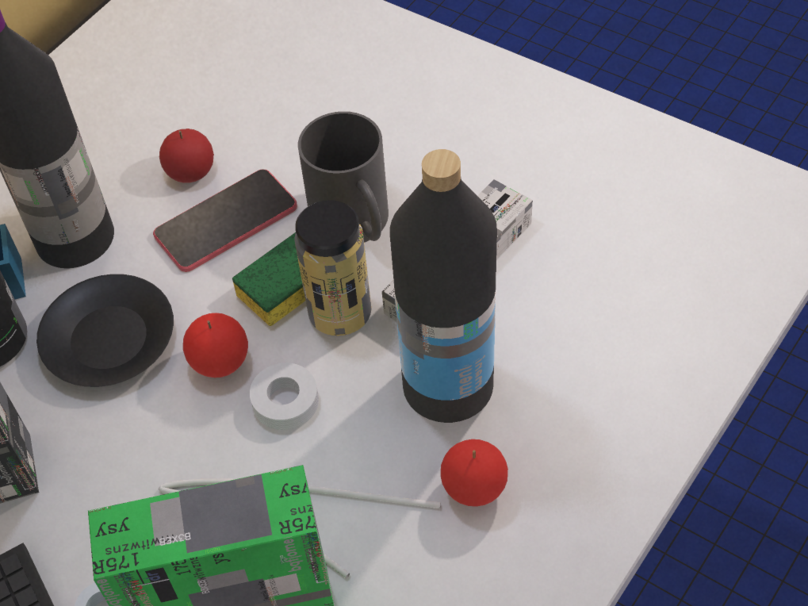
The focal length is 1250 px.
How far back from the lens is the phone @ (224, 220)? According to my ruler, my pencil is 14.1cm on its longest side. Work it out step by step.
Actual span ~ 14.9 cm
Endpoints: (166, 253), (282, 186)
Span in the image = sqrt((282 - 166)**2 + (253 - 186)**2) = 134 px
Distance = focal length * actual span / span in the image = 1250 * 14.9 / 134 = 139.0 cm
